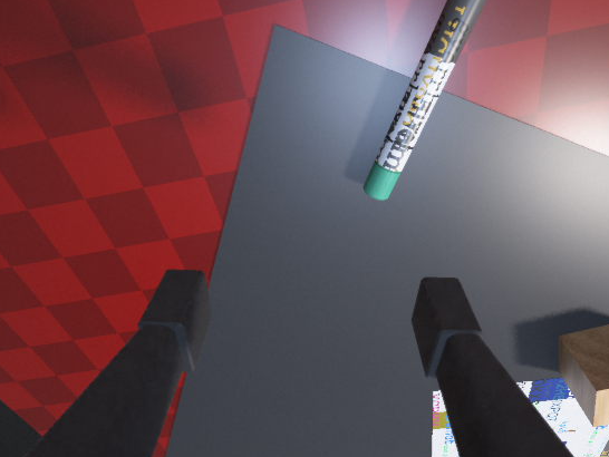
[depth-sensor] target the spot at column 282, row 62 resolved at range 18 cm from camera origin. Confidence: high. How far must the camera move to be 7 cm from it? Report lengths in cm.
11
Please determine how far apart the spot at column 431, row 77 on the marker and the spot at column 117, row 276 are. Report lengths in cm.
22.3
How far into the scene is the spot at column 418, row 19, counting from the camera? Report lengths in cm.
17
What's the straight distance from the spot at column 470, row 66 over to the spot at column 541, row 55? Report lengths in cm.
3.3
